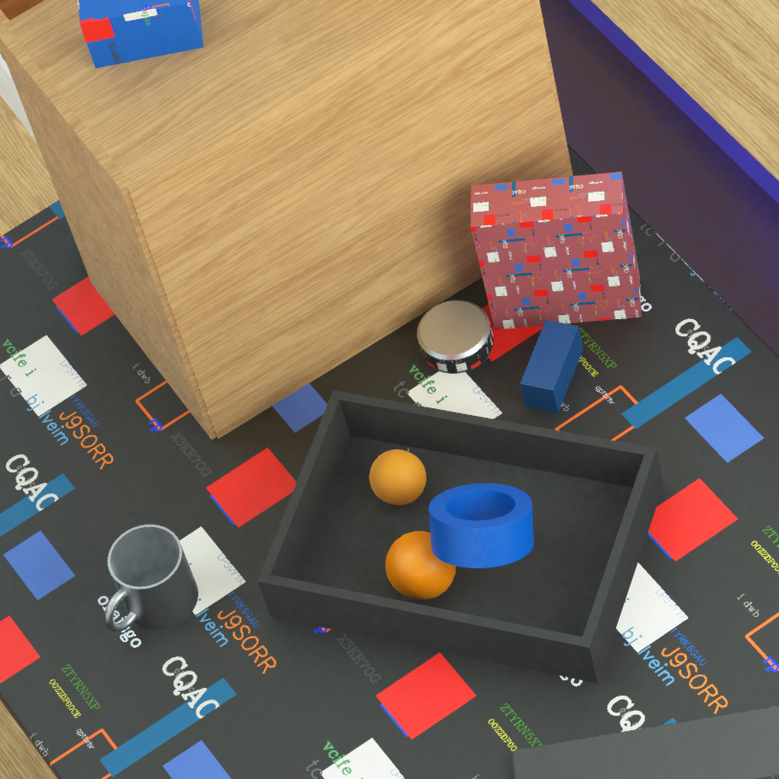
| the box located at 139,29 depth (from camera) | 3.75 metres. |
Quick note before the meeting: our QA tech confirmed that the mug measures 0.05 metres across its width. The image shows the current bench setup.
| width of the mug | 0.05 metres. |
